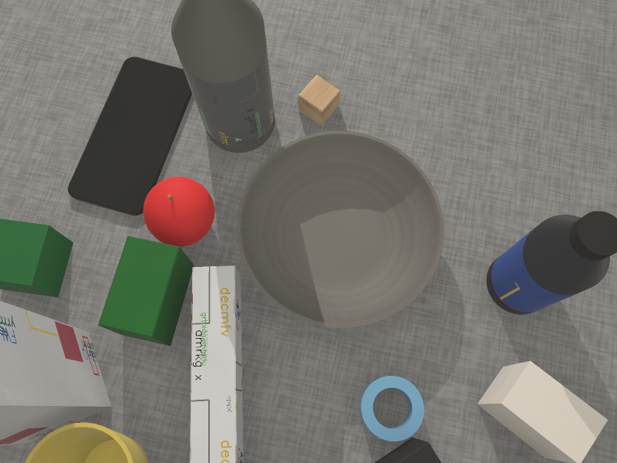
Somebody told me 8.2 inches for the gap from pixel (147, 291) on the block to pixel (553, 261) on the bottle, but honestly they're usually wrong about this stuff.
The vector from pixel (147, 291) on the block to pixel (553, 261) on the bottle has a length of 11.8 inches.
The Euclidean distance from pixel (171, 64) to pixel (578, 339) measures 18.3 inches.
